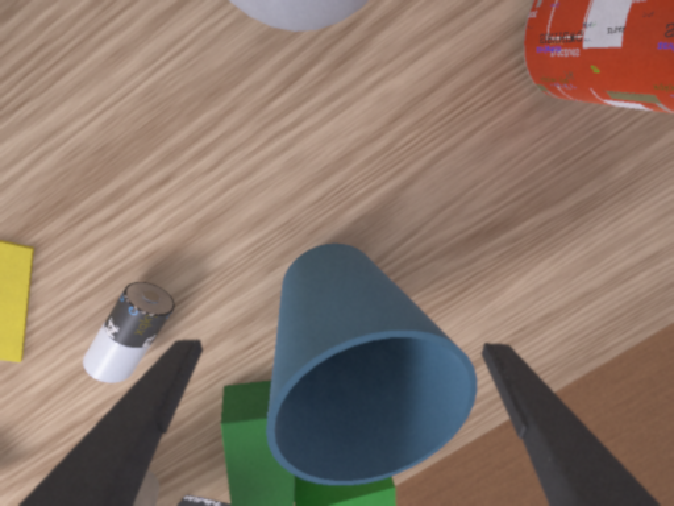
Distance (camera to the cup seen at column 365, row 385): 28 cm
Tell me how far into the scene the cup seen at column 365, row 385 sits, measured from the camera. 28 cm
